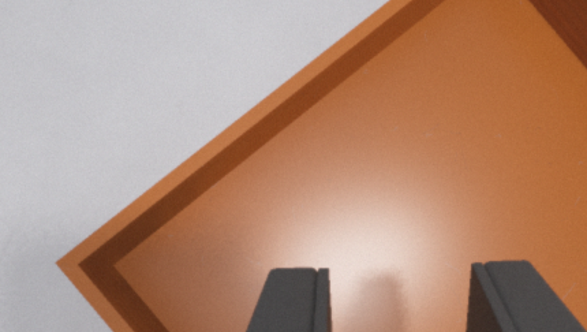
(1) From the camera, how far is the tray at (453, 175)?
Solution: 0.177 meters or so.
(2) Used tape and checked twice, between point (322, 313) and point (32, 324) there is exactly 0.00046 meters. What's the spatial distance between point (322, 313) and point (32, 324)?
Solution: I think there's been a mix-up: it looks like 0.125 meters, not 0.00046 meters.
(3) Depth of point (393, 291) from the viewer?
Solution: Looks like 0.17 meters.
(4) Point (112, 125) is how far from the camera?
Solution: Point (112, 125) sits about 0.185 meters away.
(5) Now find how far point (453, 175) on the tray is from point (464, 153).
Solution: Close to 0.009 meters.
